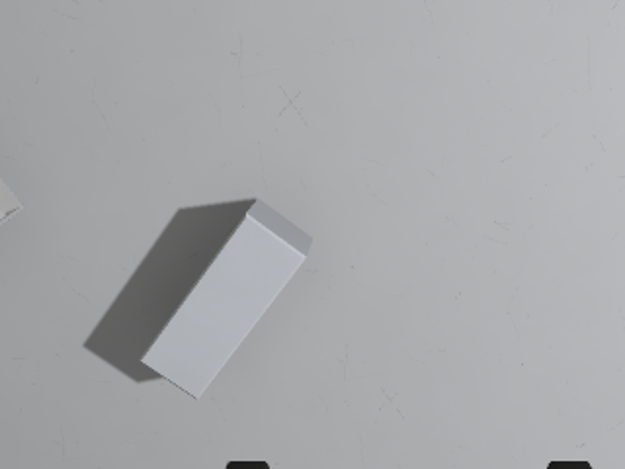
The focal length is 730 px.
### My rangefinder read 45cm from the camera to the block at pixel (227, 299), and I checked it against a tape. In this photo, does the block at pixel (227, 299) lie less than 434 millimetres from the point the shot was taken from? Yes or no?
No

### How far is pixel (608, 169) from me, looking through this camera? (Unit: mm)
464

